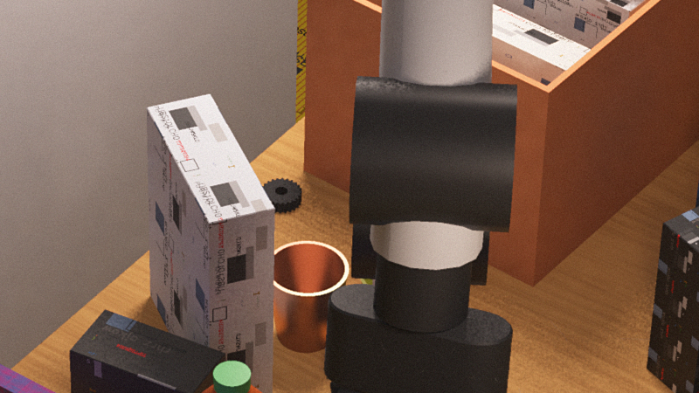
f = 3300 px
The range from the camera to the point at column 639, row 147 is 3.01 m.
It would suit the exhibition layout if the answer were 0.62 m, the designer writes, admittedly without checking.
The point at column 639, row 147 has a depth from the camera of 3.01 m.
